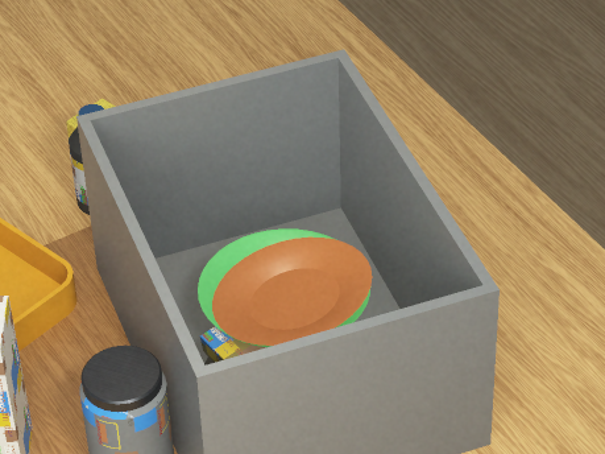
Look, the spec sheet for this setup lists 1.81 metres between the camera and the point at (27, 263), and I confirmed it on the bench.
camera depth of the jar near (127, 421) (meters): 1.54
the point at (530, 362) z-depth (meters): 1.71
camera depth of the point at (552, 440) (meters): 1.64
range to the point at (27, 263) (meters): 1.81
